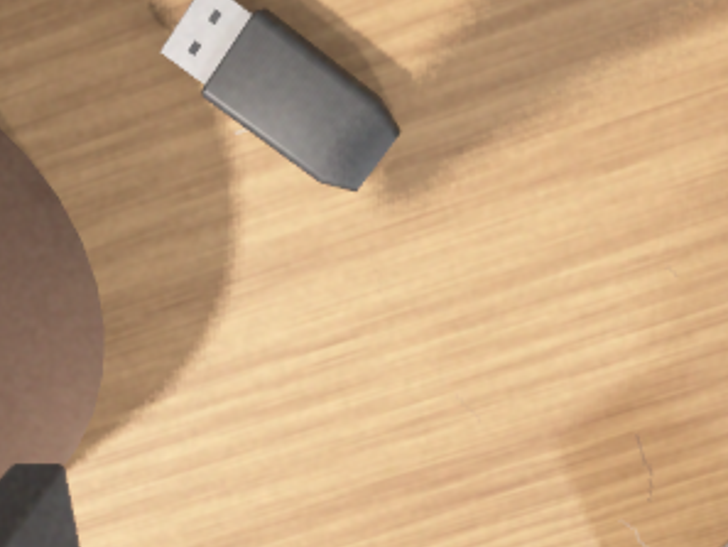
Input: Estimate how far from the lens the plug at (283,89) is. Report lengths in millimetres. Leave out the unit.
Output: 149
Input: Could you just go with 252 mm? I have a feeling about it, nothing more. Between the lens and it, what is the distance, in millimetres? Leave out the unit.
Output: 149
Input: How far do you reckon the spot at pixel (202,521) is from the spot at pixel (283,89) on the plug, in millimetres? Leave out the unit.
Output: 92
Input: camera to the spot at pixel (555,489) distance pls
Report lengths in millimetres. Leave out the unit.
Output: 178
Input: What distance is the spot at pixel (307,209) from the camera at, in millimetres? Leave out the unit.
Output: 165
